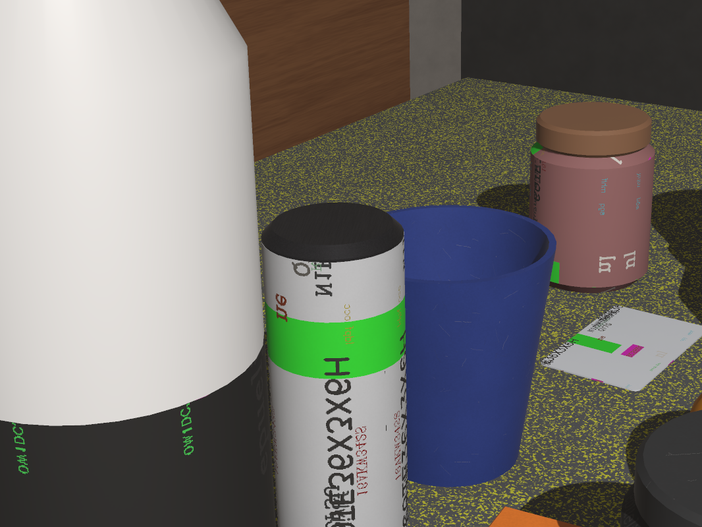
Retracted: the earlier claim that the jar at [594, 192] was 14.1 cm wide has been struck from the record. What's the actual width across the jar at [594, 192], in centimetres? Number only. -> 6.6
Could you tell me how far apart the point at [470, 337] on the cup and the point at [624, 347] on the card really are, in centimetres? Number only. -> 18.2
